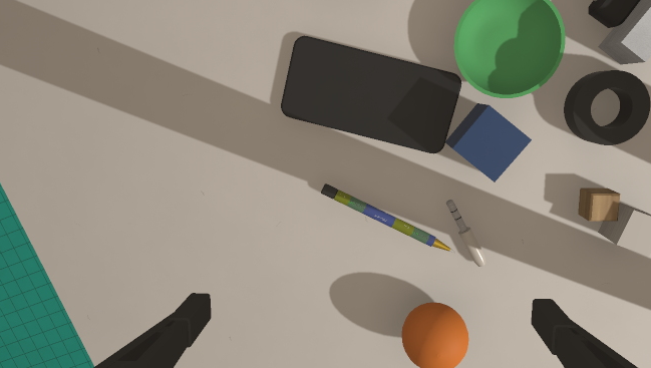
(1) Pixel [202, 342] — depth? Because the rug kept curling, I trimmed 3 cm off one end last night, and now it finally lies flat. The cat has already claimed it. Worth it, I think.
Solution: about 44.8 cm
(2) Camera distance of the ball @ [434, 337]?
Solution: about 36.2 cm
